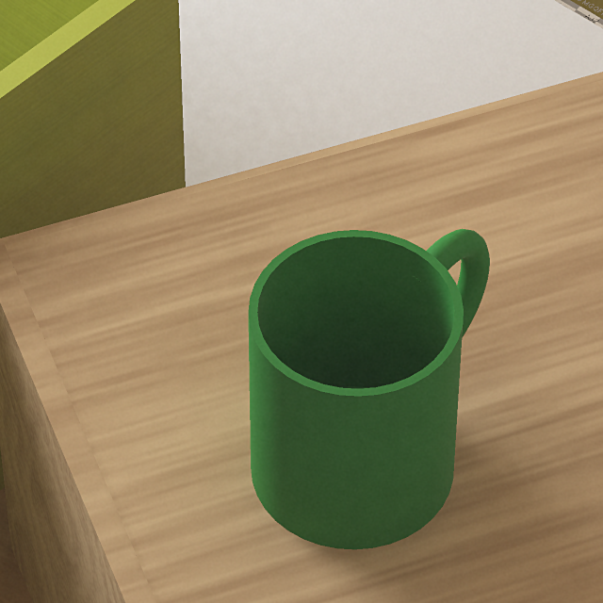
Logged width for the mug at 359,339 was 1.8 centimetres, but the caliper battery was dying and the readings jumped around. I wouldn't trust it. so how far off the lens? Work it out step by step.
True size ≈ 6.9 cm
Opposite edges: (249, 390), (458, 388)
Size in the image = sqrt((458 - 249)^2 + (390 - 388)^2) = 209 px
Focal length ≈ 3370 px
Depth = focal length * true size / size in the image = 3370 * 6.9 / 209 = 111.3 cm
